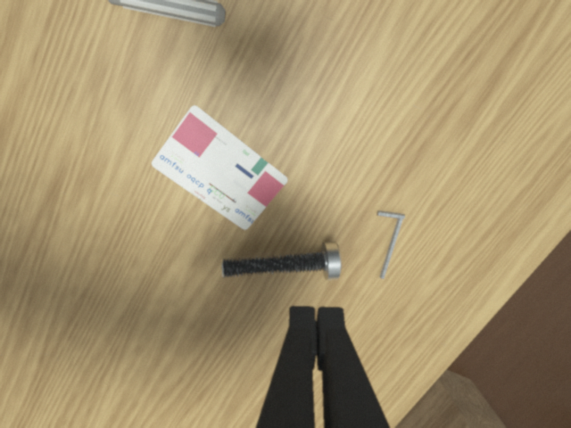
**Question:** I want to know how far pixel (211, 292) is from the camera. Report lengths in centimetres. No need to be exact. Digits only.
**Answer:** 29

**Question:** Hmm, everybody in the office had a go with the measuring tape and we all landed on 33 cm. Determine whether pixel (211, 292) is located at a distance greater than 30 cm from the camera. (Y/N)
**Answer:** Y

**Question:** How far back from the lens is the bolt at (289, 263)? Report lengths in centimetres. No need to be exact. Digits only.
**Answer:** 30

